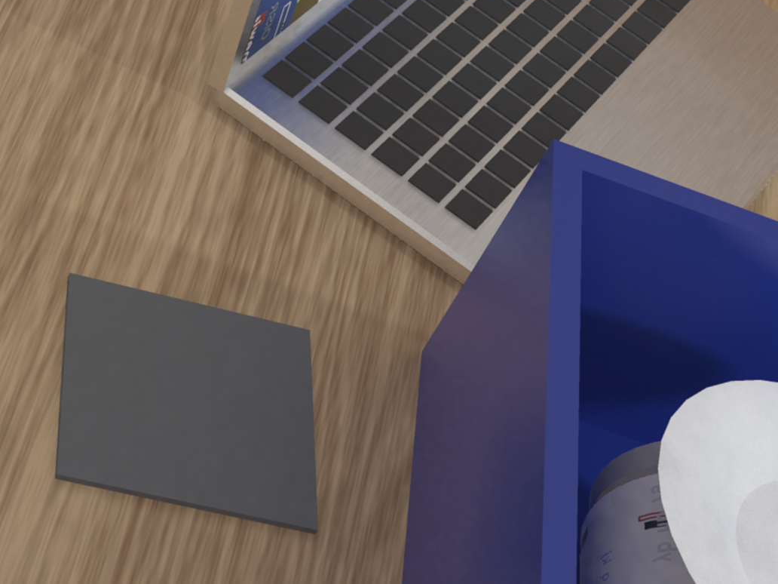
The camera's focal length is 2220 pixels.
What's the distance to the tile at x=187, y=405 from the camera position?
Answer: 80.8 cm
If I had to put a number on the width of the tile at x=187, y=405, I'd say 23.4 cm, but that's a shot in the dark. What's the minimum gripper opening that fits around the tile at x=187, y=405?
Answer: 9.7 cm
